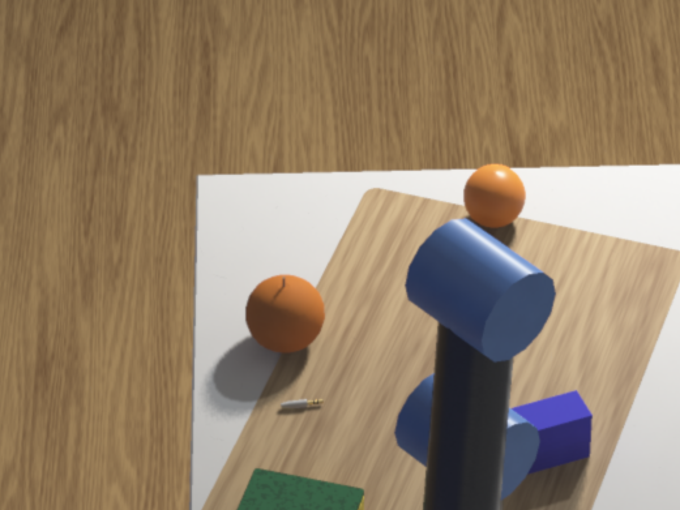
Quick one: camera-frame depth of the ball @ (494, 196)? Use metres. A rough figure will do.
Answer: The ball @ (494, 196) sits 2.8 m from the camera.
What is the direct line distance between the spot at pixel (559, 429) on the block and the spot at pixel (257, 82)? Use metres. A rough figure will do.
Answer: The 3D distance between the spot at pixel (559, 429) on the block and the spot at pixel (257, 82) comes to 1.9 m.
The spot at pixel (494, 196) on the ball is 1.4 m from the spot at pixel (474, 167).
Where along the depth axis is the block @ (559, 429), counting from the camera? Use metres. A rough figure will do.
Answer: Measured from the camera, the block @ (559, 429) is 2.5 m away.
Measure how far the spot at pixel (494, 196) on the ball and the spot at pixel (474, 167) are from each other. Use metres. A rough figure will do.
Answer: A straight line from the spot at pixel (494, 196) on the ball to the spot at pixel (474, 167) would be 1.4 m long.
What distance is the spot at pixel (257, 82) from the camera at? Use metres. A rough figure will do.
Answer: The range from the camera to the spot at pixel (257, 82) is 4.2 m.
